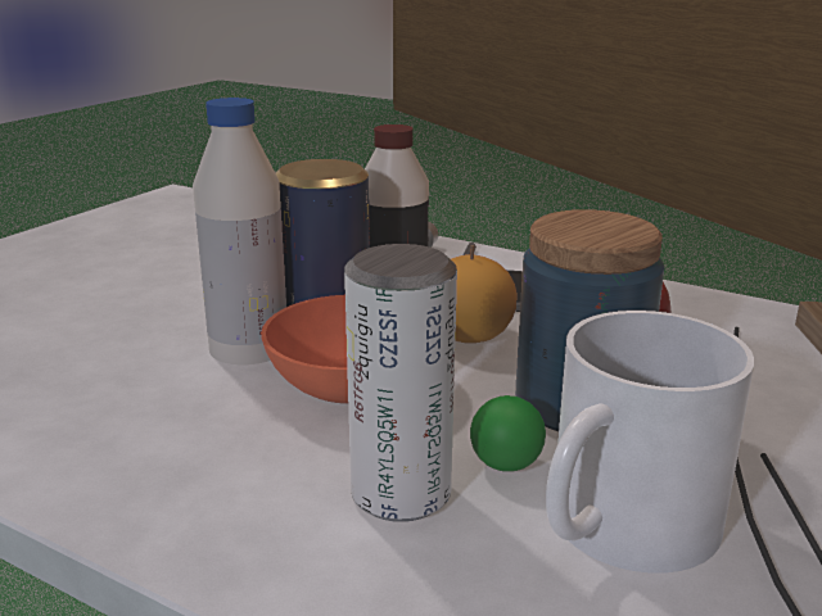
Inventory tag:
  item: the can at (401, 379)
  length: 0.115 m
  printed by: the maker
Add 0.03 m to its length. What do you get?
0.145 m

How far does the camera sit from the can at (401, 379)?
0.337 m

